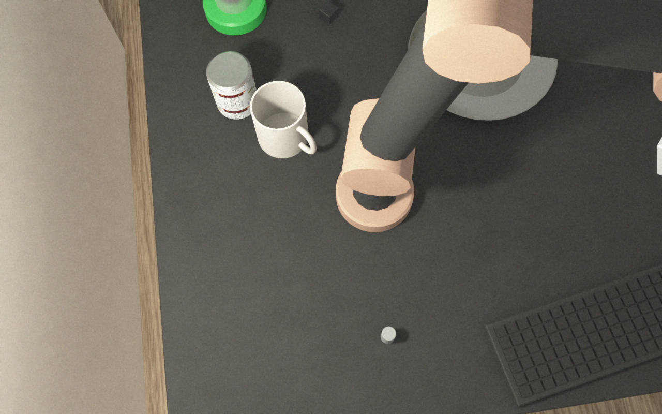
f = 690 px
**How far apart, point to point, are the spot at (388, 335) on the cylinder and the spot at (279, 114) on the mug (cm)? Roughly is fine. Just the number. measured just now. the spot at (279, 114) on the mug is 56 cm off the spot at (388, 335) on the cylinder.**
56

